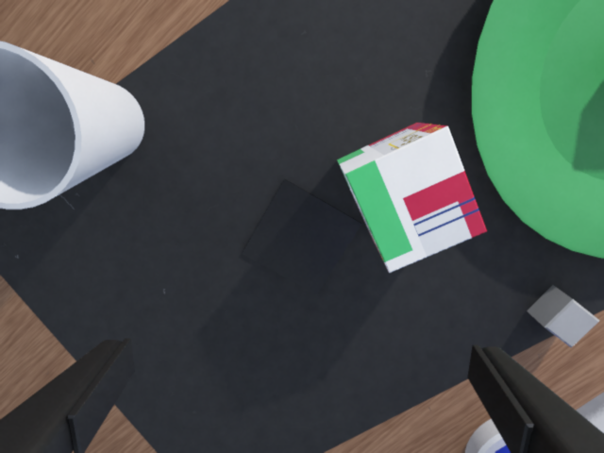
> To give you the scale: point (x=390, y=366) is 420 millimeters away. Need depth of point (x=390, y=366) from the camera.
420 millimeters
